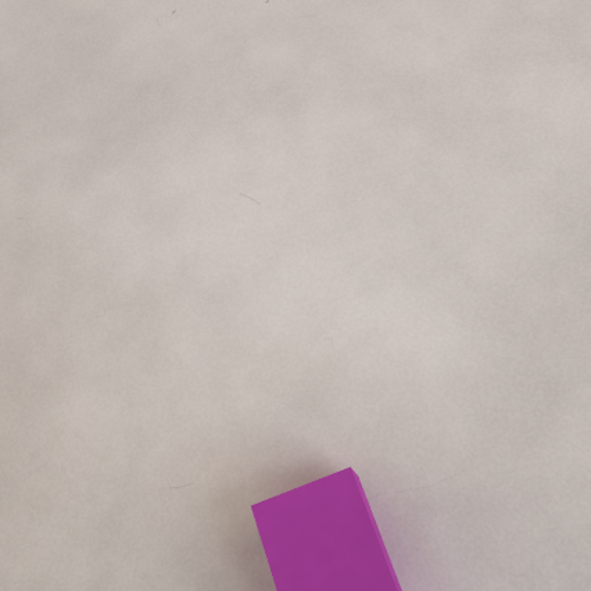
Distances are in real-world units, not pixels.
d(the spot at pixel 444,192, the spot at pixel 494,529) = 8.3 cm
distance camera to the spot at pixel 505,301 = 15.4 cm
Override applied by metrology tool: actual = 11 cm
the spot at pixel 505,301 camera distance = 11 cm
